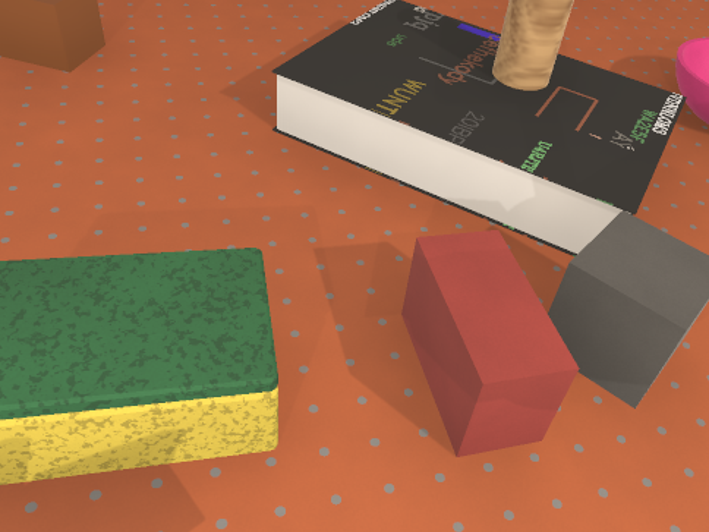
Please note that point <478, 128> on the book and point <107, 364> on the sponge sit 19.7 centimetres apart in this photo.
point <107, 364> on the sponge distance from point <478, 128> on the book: 19.7 centimetres
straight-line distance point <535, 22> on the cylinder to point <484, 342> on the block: 18.6 centimetres
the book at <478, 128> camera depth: 30.8 centimetres
